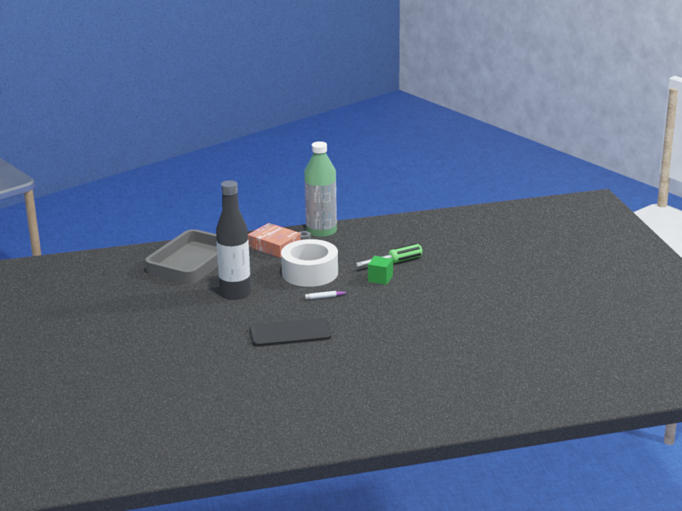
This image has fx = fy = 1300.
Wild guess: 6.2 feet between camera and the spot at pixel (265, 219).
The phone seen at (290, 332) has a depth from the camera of 7.8 feet.
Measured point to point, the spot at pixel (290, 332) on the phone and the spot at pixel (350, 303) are 0.5 feet apart.
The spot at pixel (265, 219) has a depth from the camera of 15.8 feet.
